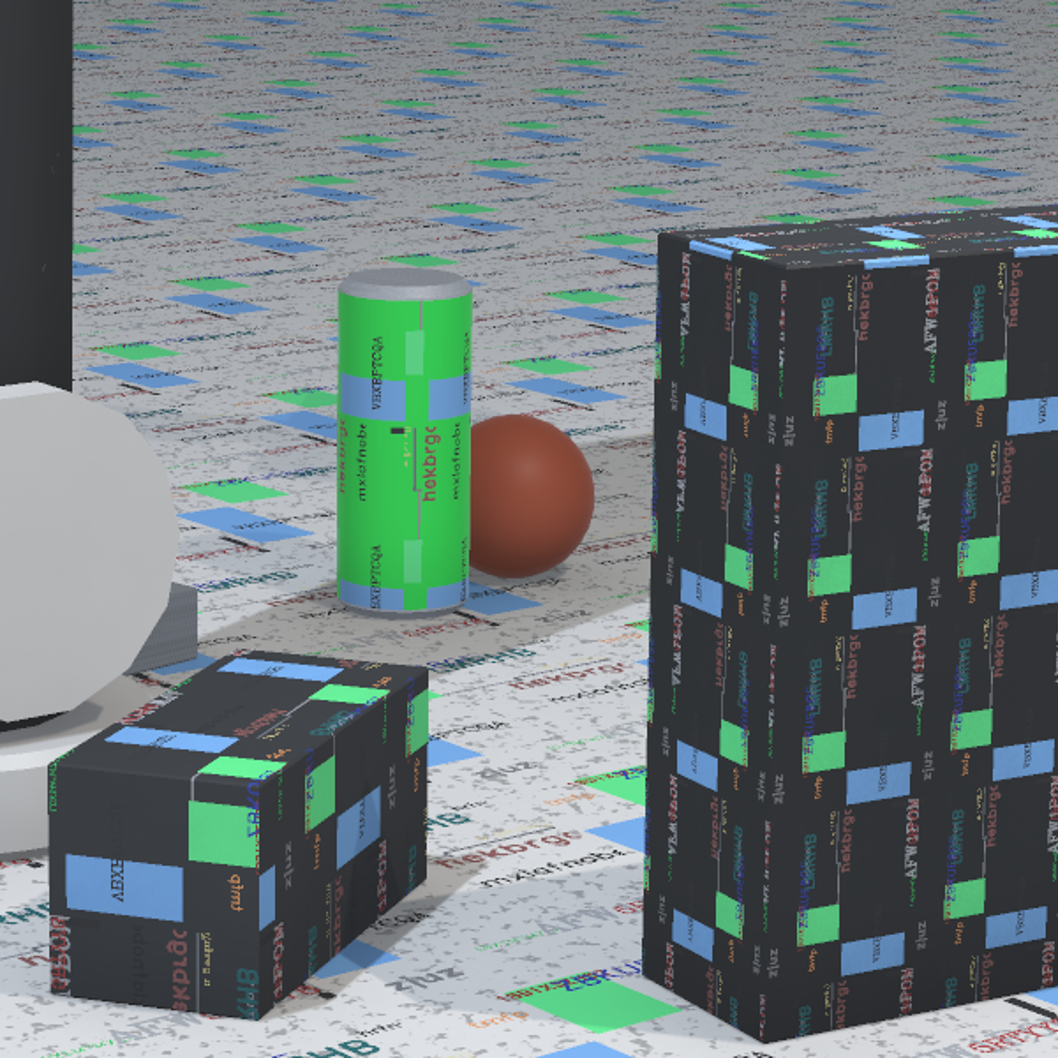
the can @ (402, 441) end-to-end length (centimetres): 13.8
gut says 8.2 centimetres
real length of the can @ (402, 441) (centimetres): 13.8
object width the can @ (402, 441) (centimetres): 5.2
